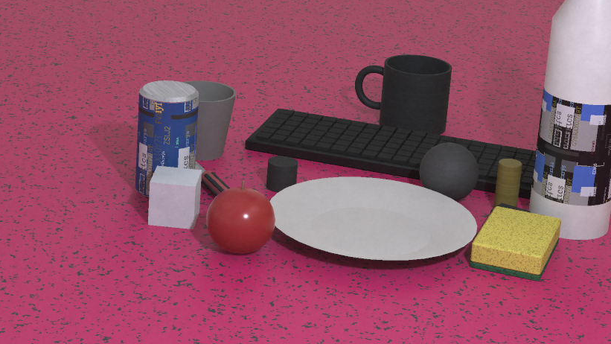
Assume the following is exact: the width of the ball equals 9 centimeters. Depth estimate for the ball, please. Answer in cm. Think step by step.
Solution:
Actual span: about 9.0 cm (your figure)
Edges: (422, 157), (476, 181)
Span in pixels = sqrt((476 - 422)^2 + (181 - 157)^2) = 59 px
Focal length: about 1590 px
Depth = focal length * actual span / span in pixels = 1590 * 9.0 / 59 = 242.5 cm
